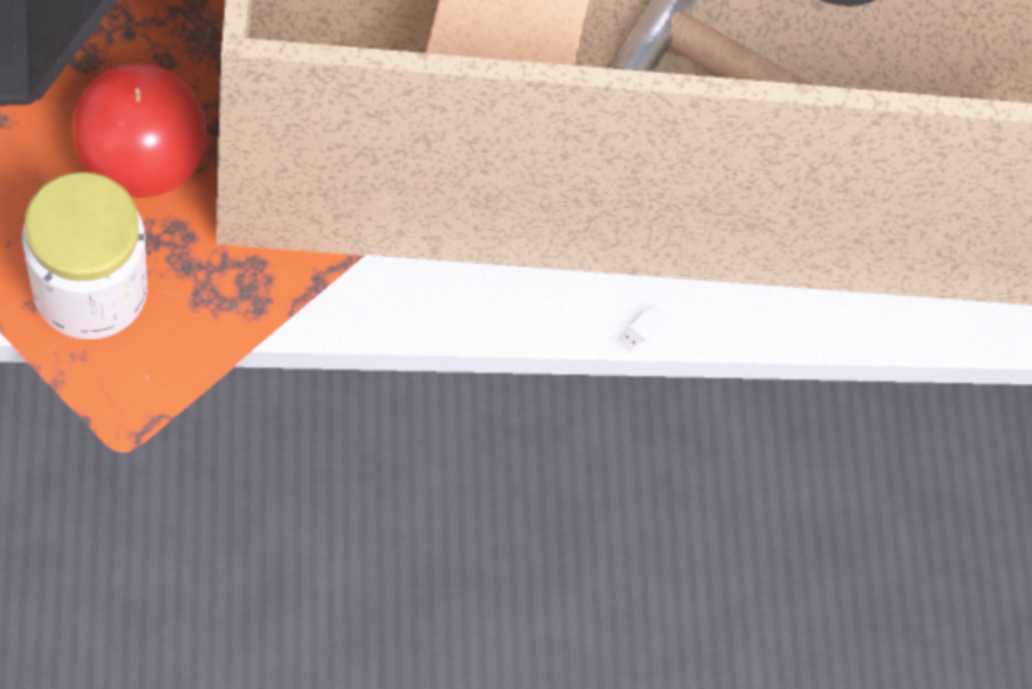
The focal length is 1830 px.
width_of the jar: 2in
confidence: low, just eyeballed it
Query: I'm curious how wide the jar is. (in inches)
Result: about 2.6in
